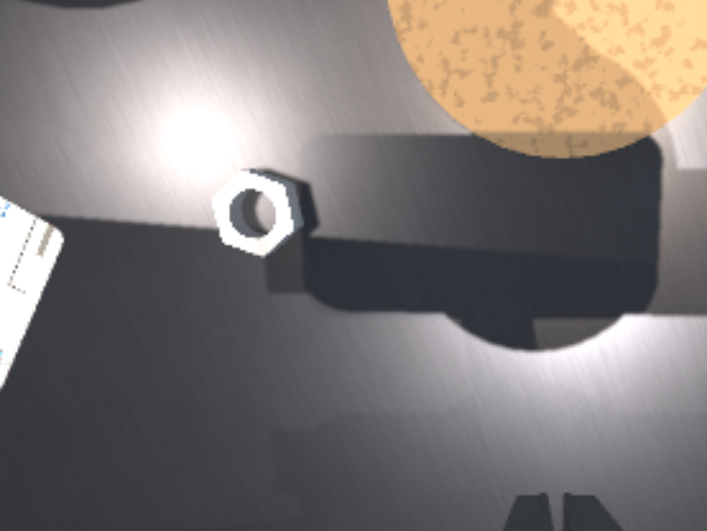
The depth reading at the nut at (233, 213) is 23.5cm.
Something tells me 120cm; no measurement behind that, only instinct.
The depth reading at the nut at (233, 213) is 23.5cm.
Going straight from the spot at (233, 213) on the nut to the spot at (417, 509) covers 9.7cm.
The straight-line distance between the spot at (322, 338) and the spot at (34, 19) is 10.9cm.
